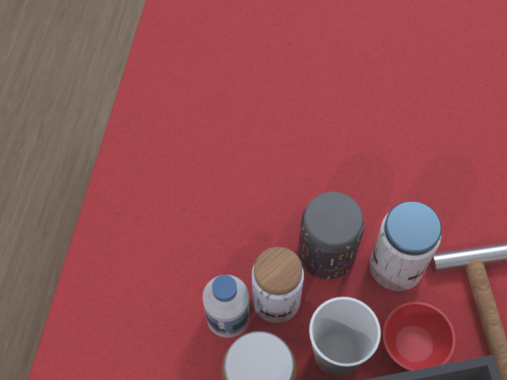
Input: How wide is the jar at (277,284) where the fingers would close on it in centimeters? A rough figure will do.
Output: 6 cm.
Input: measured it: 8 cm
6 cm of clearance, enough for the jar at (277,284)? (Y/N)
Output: N.
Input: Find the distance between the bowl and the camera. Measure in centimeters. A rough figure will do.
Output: 133 cm.
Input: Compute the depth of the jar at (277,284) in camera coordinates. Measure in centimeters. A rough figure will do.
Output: 120 cm.
